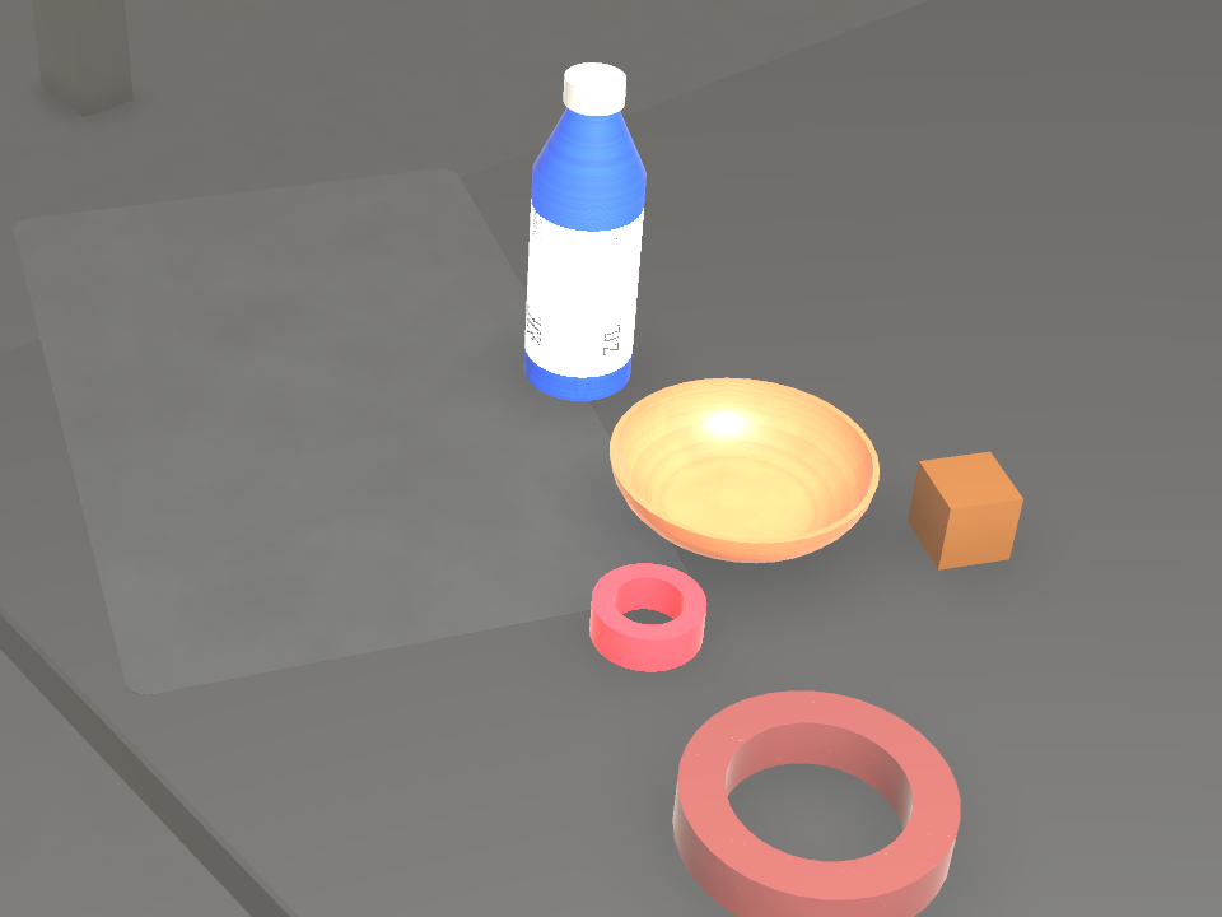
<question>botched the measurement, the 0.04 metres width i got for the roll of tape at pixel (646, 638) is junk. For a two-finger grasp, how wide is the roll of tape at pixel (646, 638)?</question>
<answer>0.05 metres</answer>
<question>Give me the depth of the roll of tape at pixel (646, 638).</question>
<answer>0.91 metres</answer>
